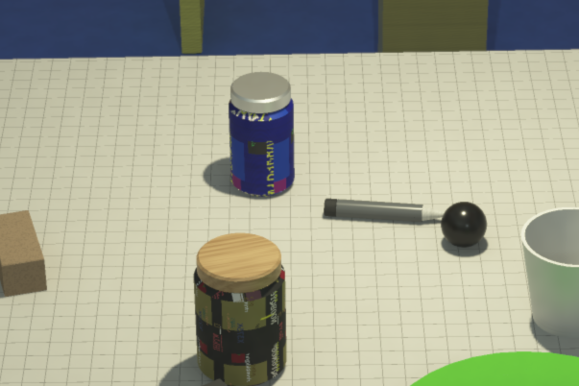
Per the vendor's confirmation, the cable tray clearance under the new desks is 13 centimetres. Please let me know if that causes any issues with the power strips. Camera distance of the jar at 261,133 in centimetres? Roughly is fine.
Around 207 centimetres
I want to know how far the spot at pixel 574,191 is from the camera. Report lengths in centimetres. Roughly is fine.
Around 211 centimetres
